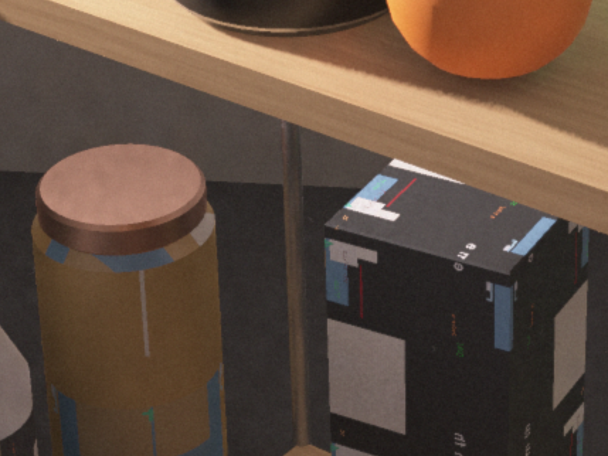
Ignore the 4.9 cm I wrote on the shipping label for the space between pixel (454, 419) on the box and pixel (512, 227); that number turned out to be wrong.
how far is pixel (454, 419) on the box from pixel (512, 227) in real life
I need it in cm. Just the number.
7.5
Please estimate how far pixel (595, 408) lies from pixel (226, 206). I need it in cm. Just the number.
26.4
